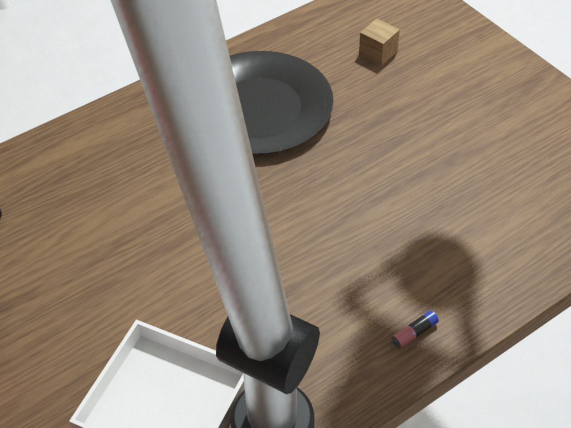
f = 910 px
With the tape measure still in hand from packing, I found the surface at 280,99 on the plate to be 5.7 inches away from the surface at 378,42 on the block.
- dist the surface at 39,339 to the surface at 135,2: 24 inches
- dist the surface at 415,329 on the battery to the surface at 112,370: 11.6 inches
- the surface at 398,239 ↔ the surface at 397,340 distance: 5.4 inches
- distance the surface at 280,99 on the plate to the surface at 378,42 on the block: 5.7 inches
